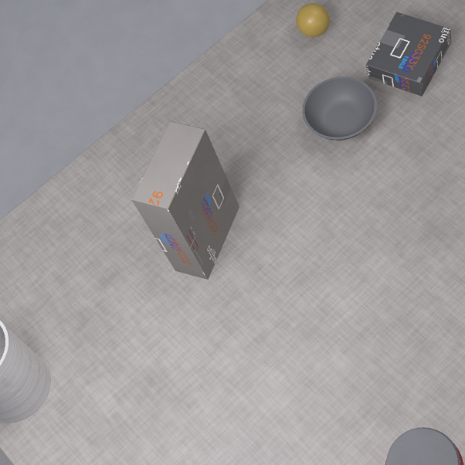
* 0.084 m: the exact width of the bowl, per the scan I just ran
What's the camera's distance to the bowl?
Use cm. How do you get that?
Physical size = 8.4 cm (from the question)
Opposite edges: (315, 132), (364, 83)
Apparent size = sqrt((364 - 315)^2 + (132 - 83)^2) = 69 px
Focal length: about 1050 px
Depth = focal length * physical size / apparent size = 1050 * 8.4 / 69 = 127.8 cm
